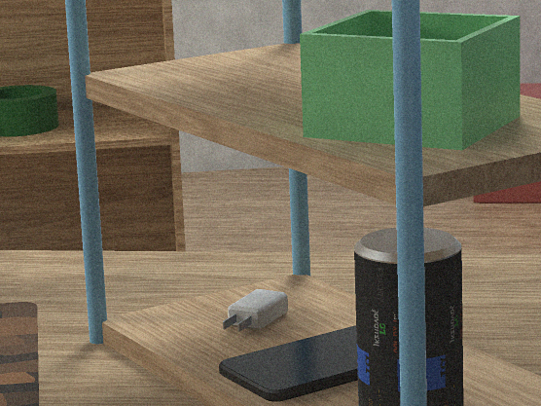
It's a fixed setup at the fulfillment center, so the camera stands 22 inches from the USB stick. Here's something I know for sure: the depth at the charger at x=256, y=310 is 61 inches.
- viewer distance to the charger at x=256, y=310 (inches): 61
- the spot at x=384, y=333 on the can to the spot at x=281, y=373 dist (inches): 7
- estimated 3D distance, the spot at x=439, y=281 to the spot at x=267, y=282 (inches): 18
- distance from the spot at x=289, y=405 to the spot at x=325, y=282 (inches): 13
